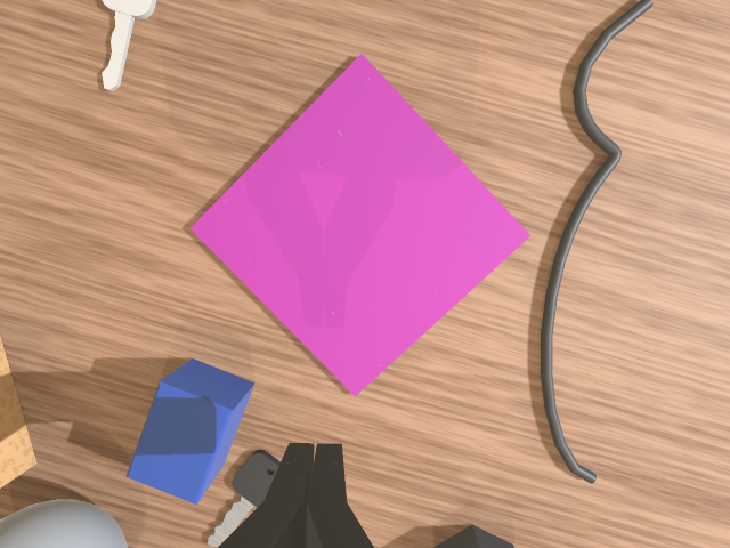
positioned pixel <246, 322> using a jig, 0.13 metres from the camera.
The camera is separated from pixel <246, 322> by 0.13 metres.
